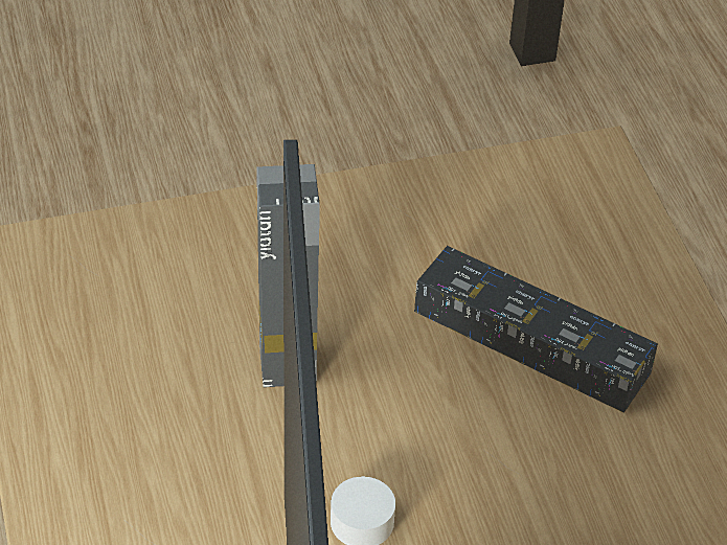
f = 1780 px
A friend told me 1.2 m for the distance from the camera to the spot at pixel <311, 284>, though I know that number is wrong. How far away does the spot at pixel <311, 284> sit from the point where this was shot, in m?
1.352 m
